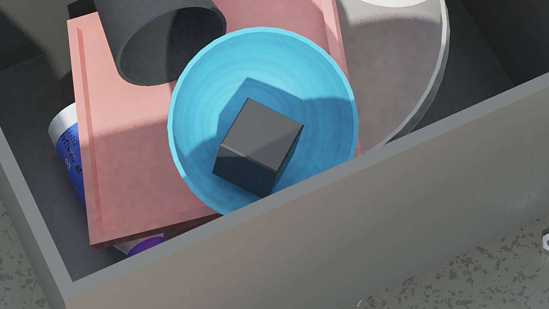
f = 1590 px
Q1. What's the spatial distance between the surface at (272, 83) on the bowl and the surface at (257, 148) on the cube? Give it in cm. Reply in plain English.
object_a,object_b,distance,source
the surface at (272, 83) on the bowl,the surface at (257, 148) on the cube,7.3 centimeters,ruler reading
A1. 7.3 centimeters

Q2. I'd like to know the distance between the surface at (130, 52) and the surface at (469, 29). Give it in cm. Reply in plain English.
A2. 28.5 centimeters

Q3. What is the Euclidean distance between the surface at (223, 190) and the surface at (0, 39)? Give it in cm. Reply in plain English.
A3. Straight line: 25 centimeters.

